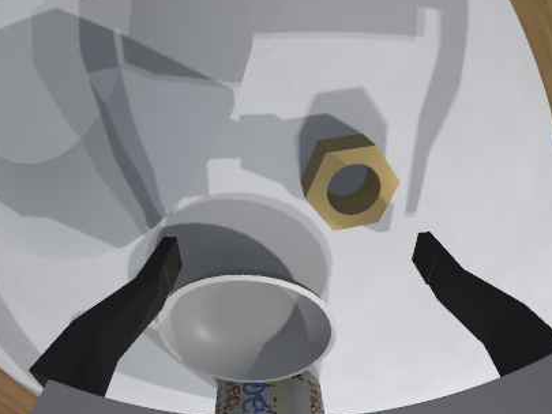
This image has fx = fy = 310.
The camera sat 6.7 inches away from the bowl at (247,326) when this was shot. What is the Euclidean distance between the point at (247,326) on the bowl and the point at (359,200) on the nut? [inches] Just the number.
3.9
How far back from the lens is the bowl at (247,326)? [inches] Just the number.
6.7
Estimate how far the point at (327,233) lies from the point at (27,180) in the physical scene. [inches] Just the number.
6.1
